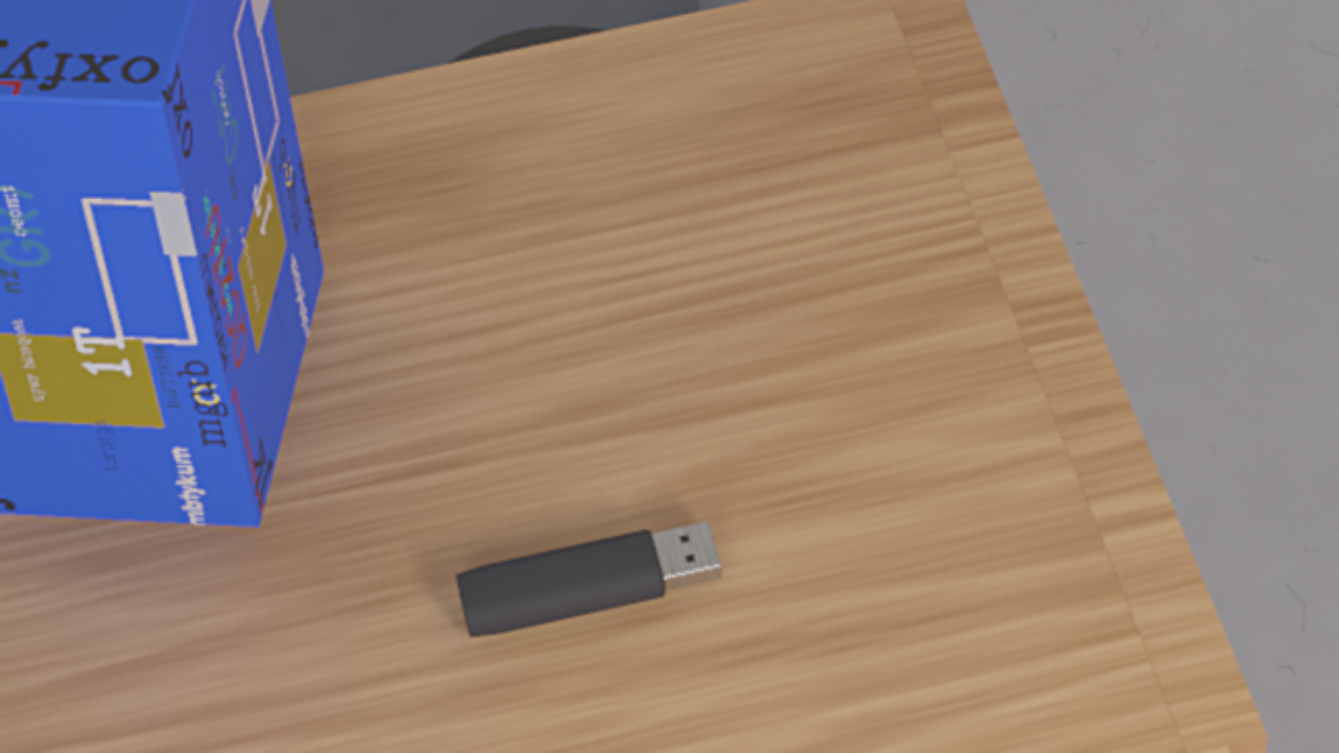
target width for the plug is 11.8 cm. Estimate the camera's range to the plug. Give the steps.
True span: about 1.4 cm
Edge pixels: (582, 545), (597, 612)
Apparent span = sqrt((597 - 582)^2 + (612 - 545)^2) = 69 px
Focal length: about 4100 px
Depth = focal length * true span / apparent span = 4100 * 1.4 / 69 = 83.2 cm
